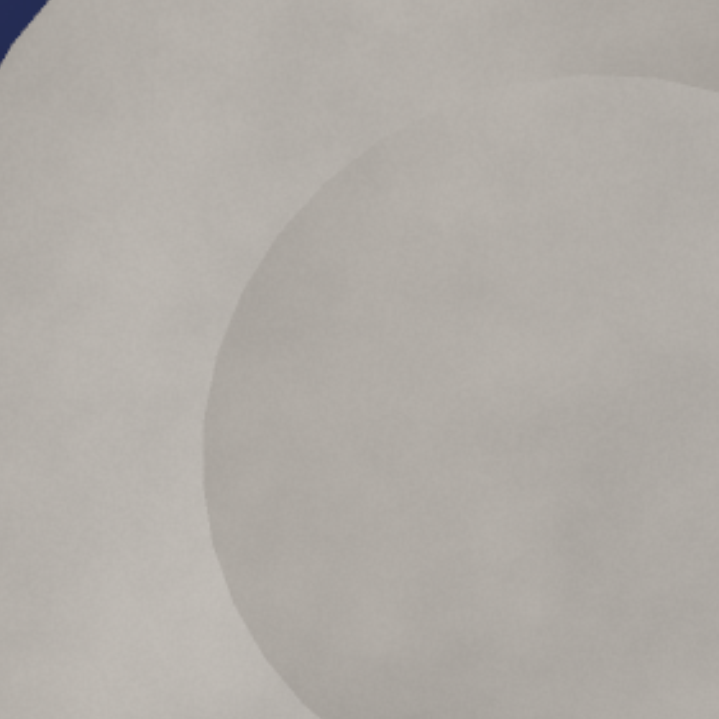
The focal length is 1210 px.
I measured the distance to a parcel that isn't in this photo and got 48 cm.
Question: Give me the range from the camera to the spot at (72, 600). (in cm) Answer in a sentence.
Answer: The spot at (72, 600) is at a depth of 22.2 cm.

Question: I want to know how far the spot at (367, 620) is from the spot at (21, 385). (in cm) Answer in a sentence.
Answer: The segment joining the spot at (367, 620) and the spot at (21, 385) has a length of 7.9 cm.

